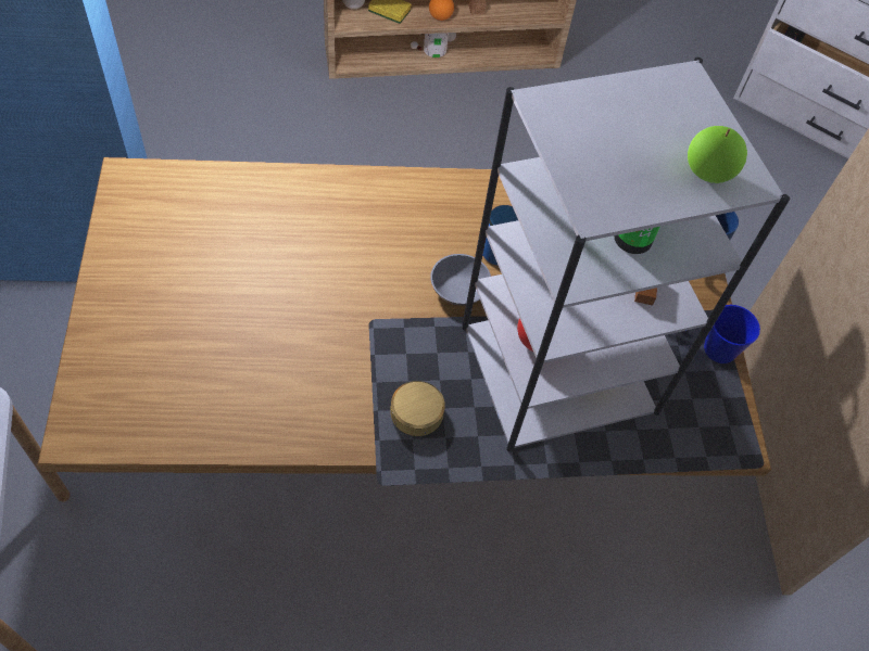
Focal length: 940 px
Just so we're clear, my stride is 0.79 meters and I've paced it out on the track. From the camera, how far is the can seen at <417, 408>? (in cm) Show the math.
Real size: about 8.2 cm
Edge pixels: (391, 408), (443, 408)
Size in pixels = 443 - 391 = 52 px
Depth = focal length * real size / size in pixels = 940 * 8.2 / 52 = 148.2 cm
